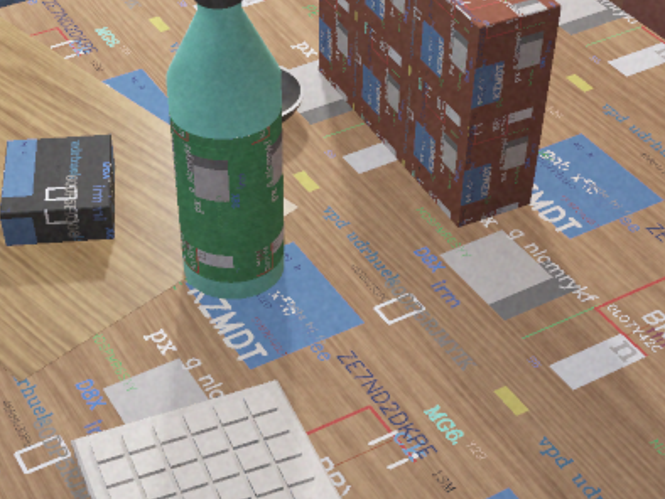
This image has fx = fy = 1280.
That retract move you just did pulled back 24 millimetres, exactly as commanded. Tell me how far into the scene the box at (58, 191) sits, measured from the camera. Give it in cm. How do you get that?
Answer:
True size ≈ 7.7 cm
Edge pixels: (2, 193), (113, 186)
Size in pixels = √((113 - 2)² + (193 - 186)²) = 111 px
Depth = focal length × true size / size in pixels = 1280 × 7.7 / 111 = 88.8 cm
